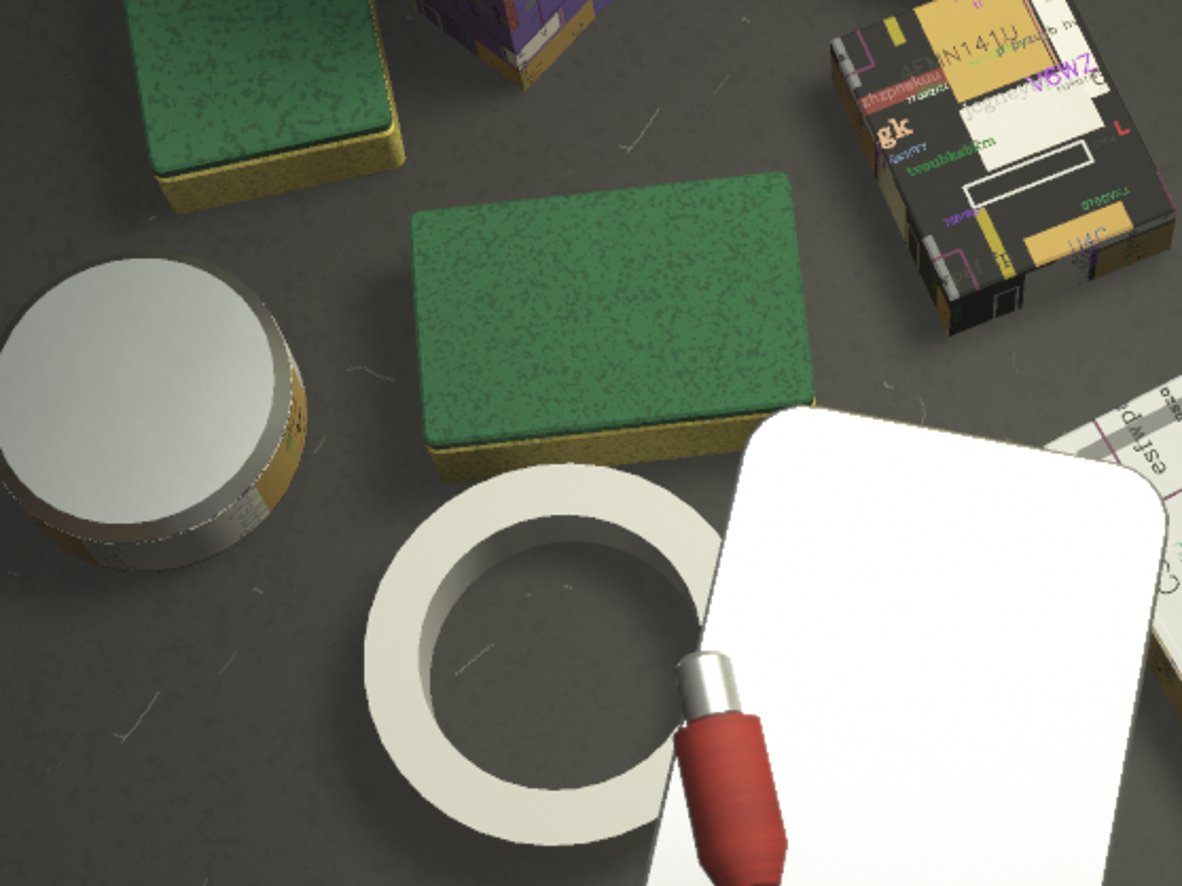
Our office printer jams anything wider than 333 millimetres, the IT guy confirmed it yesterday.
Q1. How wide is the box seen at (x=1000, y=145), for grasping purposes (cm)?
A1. 7.2 centimeters

